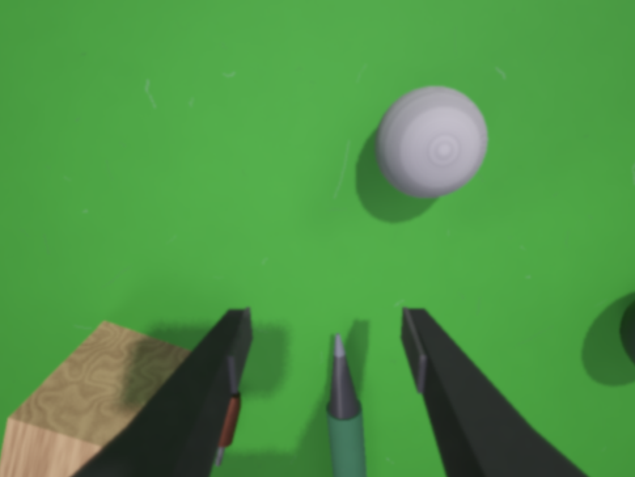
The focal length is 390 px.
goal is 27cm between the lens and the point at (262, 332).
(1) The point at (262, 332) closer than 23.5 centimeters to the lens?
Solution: yes
